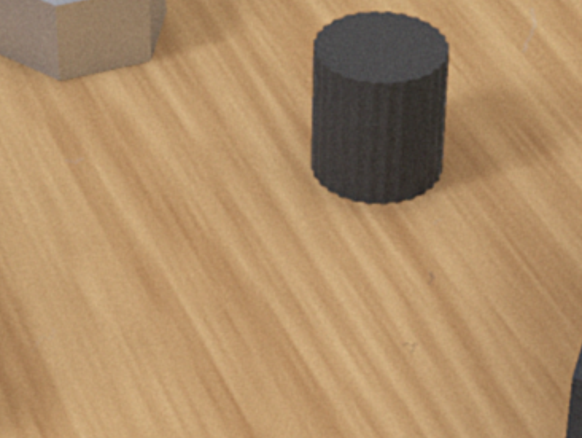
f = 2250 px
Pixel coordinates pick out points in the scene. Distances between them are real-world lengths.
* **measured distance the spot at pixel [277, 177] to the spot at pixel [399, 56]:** 2.6 cm
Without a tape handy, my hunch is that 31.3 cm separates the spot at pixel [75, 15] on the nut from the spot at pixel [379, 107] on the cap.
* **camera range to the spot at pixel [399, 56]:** 31.2 cm
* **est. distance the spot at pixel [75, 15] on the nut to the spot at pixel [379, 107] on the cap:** 5.5 cm
